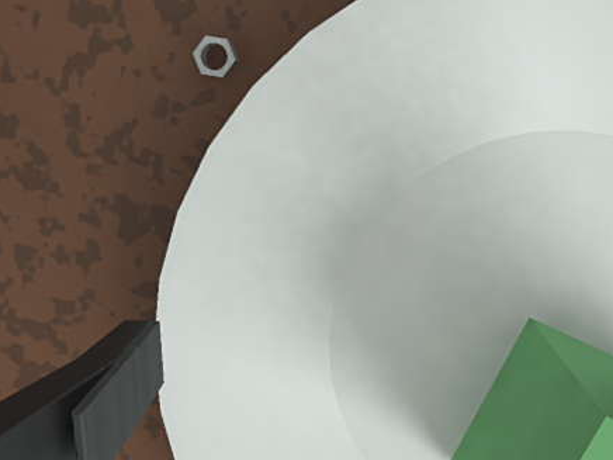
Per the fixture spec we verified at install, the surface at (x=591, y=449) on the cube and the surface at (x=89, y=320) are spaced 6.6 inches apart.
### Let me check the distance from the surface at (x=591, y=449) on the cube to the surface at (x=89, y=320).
I get 6.6 inches.

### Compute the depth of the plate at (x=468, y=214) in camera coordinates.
It's 7.4 inches away.

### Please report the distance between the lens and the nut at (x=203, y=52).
The depth is 7.2 inches.

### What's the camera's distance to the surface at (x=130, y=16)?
It's 7.4 inches away.

